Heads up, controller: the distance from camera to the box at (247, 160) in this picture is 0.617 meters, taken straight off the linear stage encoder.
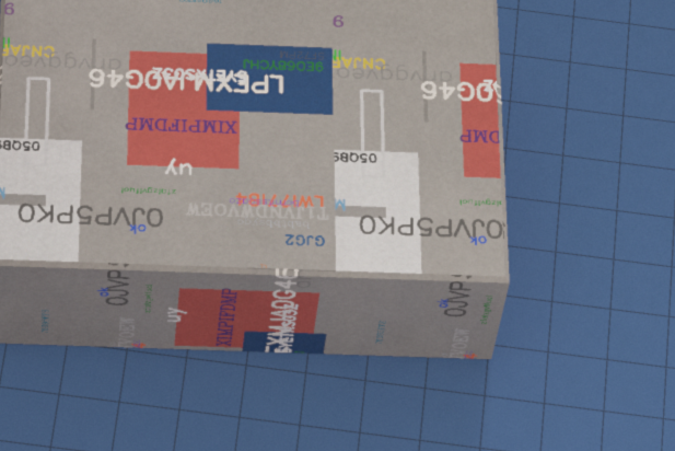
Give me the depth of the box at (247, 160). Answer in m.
0.617 meters
